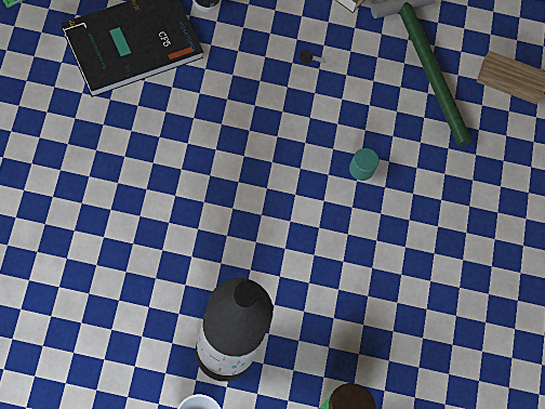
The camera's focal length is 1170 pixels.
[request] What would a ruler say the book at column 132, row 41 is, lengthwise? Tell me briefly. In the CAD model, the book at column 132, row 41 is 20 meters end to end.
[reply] 20 meters can't be right. It looks like about 0.2 meters.
